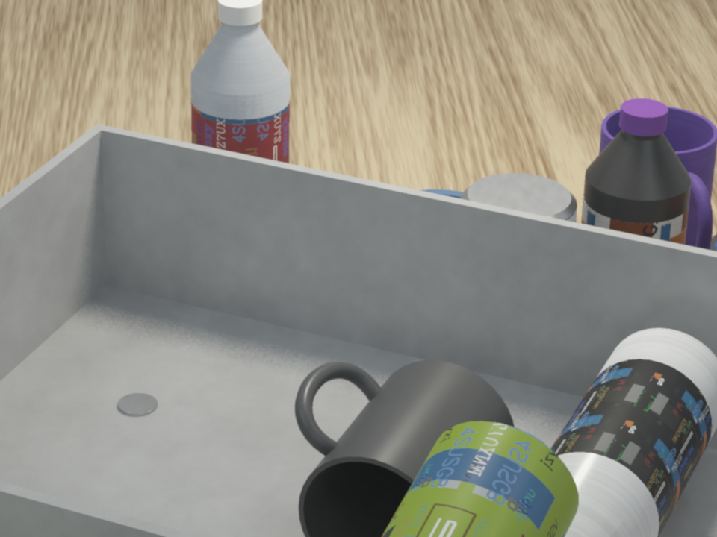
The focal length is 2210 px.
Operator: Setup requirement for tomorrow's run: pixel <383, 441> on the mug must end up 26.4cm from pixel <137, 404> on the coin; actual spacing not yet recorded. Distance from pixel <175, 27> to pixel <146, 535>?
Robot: 94.2cm.
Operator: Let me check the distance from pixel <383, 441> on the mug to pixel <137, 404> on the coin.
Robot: 23.9cm.
